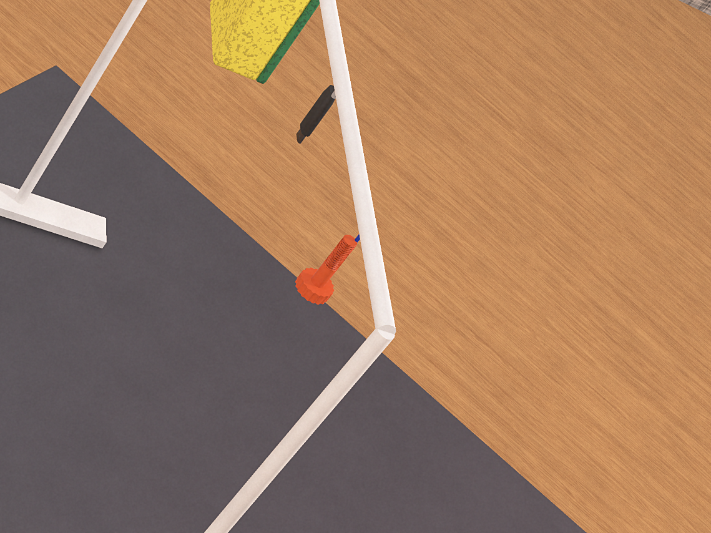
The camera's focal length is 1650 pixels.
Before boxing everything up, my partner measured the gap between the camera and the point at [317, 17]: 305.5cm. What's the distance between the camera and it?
You said it's 305.5cm.

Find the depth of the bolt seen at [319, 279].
Depth: 78cm.

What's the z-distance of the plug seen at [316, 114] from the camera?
84.9cm from the camera.

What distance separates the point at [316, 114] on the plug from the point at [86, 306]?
I get 49.4cm.

